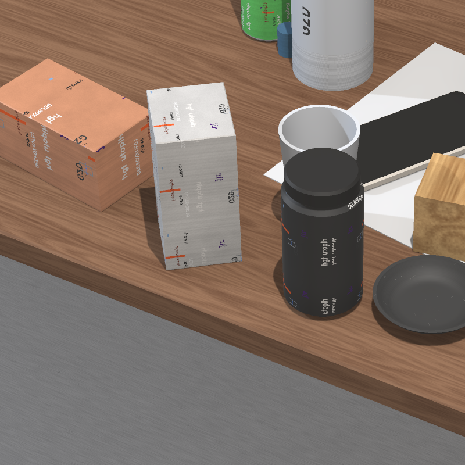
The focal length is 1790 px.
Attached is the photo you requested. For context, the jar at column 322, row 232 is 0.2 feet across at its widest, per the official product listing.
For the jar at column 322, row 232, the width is 0.2 feet.
